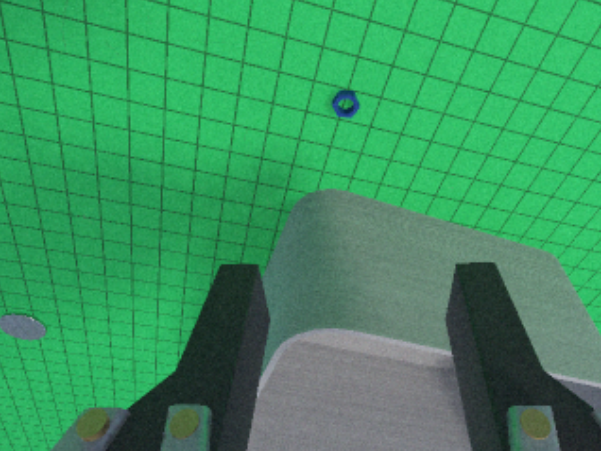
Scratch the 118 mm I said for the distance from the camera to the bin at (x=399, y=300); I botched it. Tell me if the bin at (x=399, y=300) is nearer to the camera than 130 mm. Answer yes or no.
No
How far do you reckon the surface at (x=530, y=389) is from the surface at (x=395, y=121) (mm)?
Roughly 123 mm
